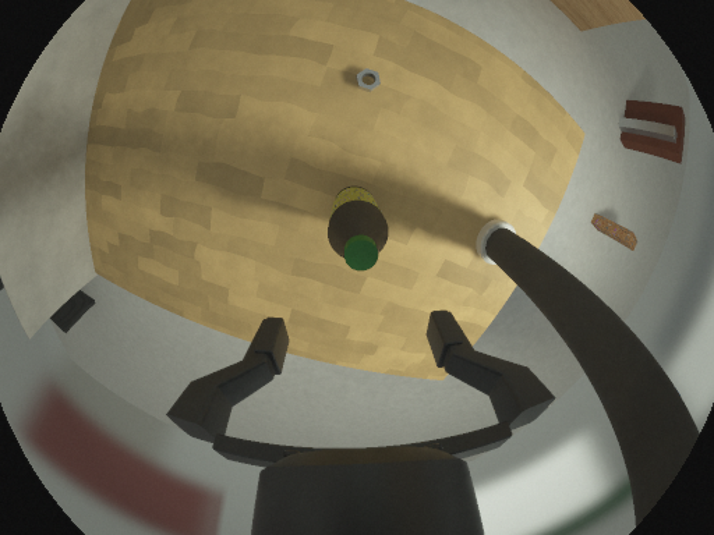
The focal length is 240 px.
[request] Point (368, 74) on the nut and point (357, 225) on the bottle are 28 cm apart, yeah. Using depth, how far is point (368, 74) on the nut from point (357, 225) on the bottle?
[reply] 28 cm.
